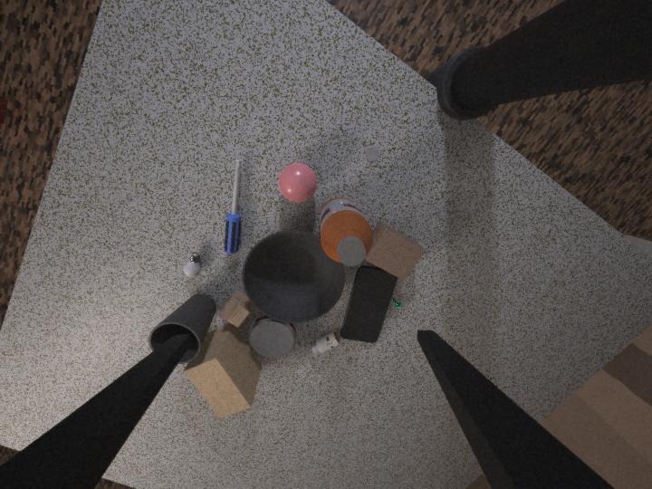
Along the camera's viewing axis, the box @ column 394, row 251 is 424 millimeters out.
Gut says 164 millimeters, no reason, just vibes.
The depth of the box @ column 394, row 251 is 424 millimeters.
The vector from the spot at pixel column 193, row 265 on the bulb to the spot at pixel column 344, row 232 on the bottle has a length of 279 millimeters.
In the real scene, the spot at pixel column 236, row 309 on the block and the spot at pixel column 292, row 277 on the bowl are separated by 106 millimeters, point to point.
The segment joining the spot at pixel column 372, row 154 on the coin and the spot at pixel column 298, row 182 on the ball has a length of 129 millimeters.
